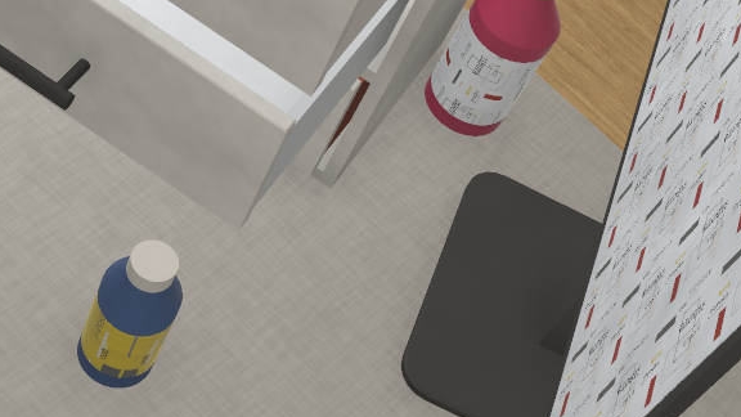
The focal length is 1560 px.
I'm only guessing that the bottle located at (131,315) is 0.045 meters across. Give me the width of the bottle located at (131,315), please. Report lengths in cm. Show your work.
Depth ≈ 96.9 cm
Edge pixels: (95, 297), (169, 330)
Apparent span = √((169 − 95)² + (330 − 297)²) = 81 px
Real span = depth × apparent span ÷ focal length = 96.9 × 81 ÷ 1560 = 5.0 cm
